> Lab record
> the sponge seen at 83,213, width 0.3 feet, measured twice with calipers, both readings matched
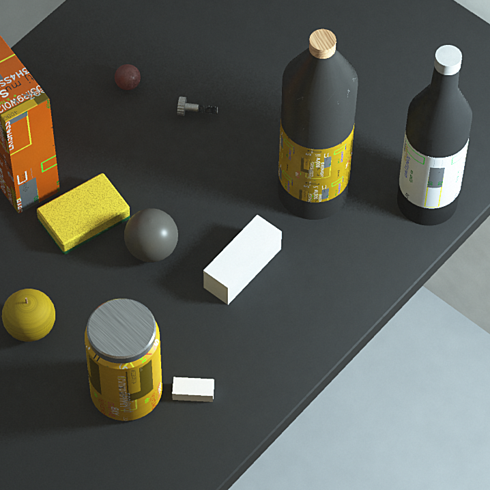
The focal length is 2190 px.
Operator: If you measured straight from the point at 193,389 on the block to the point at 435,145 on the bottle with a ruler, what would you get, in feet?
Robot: 1.8
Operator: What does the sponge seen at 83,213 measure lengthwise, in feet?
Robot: 0.4
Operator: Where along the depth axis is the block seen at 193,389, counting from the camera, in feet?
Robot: 11.5
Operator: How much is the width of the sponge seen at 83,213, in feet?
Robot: 0.3
